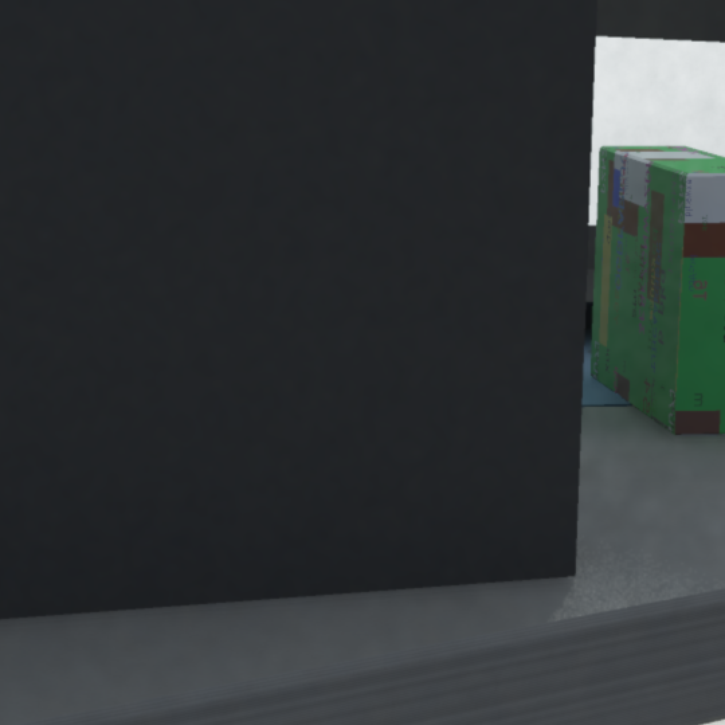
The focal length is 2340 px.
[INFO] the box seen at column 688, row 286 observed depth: 64 cm
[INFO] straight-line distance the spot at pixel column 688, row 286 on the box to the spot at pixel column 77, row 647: 25.4 cm
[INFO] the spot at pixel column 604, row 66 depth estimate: 343.3 cm
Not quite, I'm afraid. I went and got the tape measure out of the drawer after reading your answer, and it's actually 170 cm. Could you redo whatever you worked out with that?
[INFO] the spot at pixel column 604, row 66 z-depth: 170 cm
